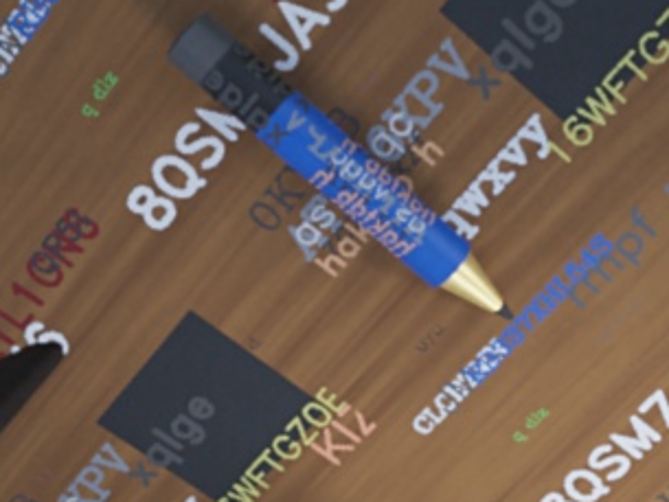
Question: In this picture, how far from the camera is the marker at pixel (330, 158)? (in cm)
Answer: Maybe 17.5 cm.

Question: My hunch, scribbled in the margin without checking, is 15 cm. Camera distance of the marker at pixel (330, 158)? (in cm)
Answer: Roughly 17.5 cm from the viewpoint.

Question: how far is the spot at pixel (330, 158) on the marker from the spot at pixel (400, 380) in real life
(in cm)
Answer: Roughly 7.8 cm.

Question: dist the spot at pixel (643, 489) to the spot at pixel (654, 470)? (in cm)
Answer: 0.8 cm or so.

